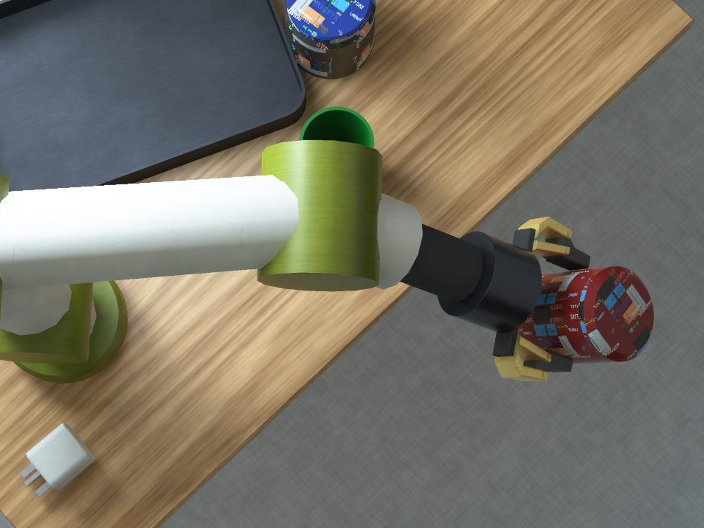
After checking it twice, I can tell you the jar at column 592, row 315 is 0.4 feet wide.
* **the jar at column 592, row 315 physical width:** 0.4 feet
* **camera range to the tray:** 6.1 feet
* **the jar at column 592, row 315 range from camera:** 5 feet
